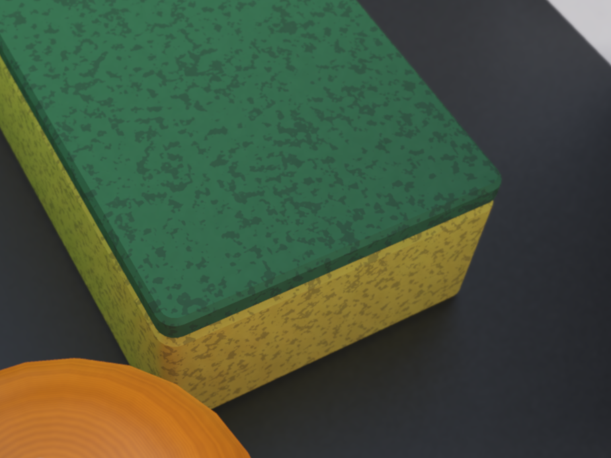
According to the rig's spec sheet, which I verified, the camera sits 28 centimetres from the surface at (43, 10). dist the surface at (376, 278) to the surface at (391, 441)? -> About 4.2 centimetres.
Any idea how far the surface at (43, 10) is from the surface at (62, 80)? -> About 2.5 centimetres.
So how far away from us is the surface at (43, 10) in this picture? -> 28 centimetres.
